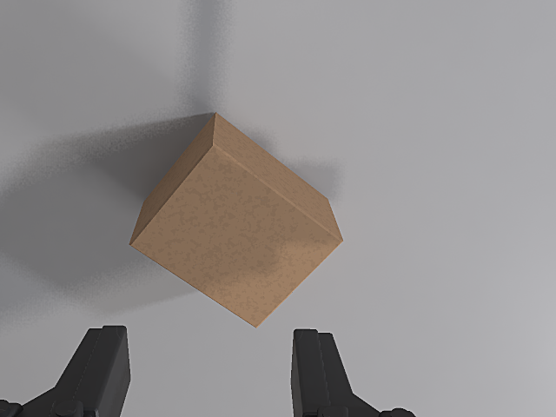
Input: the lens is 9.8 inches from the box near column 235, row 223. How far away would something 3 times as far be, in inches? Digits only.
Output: 29.4
